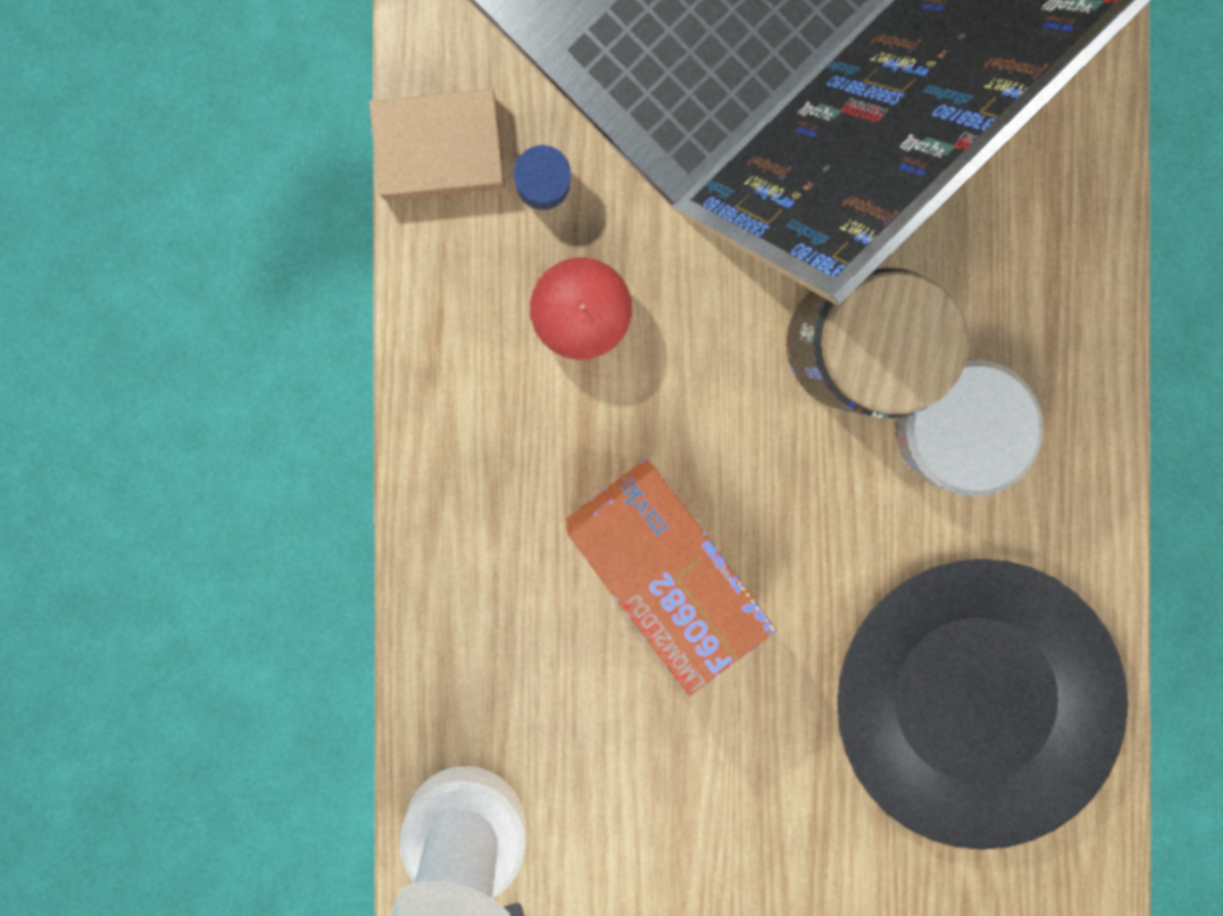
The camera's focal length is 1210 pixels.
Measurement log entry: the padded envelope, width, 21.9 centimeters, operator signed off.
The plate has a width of 18.4 centimeters.
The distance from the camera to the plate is 78 centimeters.
